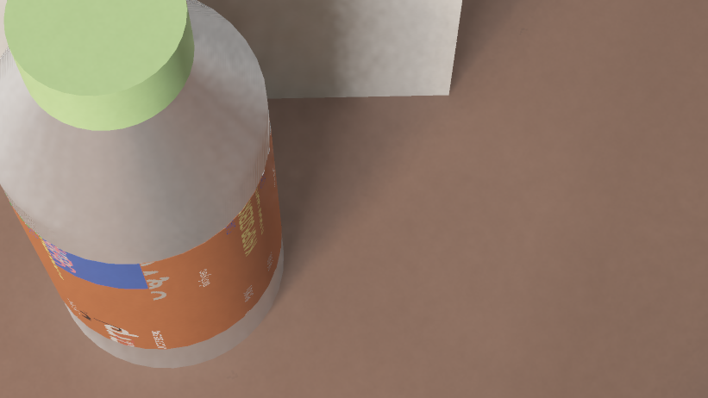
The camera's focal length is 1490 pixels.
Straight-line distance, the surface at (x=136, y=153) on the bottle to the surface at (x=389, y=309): 10.7 cm.
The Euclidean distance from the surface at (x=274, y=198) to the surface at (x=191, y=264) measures 3 cm.
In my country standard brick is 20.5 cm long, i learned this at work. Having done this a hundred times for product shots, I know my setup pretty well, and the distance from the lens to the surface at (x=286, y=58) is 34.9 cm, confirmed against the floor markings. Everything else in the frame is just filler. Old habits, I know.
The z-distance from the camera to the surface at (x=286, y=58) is 34.9 cm.
